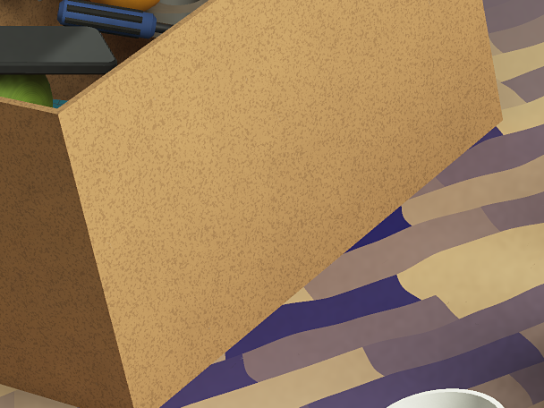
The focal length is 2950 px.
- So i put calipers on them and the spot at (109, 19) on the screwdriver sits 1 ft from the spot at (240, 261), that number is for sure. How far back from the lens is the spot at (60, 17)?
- 8.4 ft.
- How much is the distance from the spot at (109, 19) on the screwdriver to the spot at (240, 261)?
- I'll go with the given 1 ft.
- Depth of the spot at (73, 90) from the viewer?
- The depth is 9 ft.
